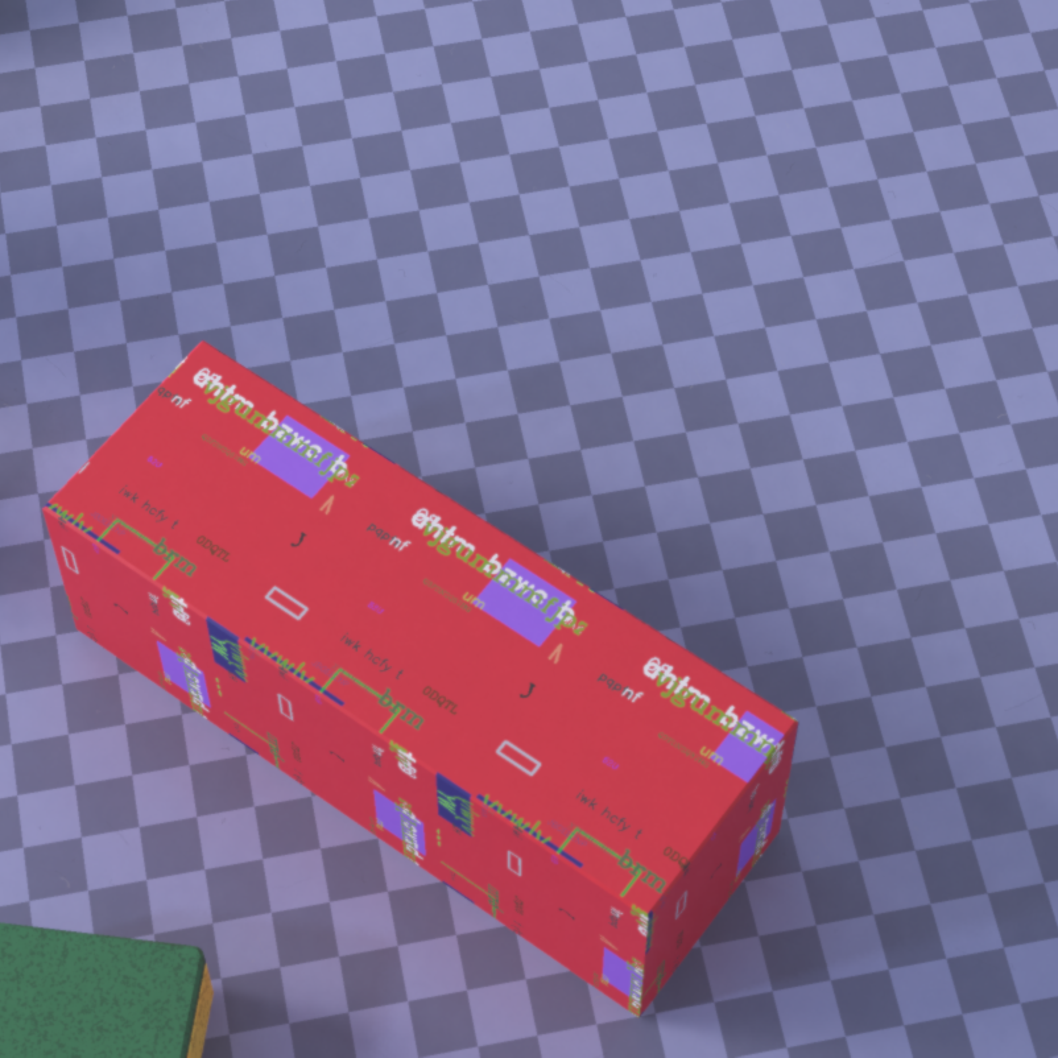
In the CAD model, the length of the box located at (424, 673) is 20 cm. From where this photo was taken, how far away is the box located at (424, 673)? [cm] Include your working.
Real span ≈ 20.0 cm (as stated)
Opposite edges: (104, 445), (739, 883)
Span in pixels = √((739 - 104)² + (883 - 445)²) = 771 px
Focal length ≈ 2890 px
Depth = focal length × real span / span in pixels = 2890 × 20.0 / 771 = 75.0 cm
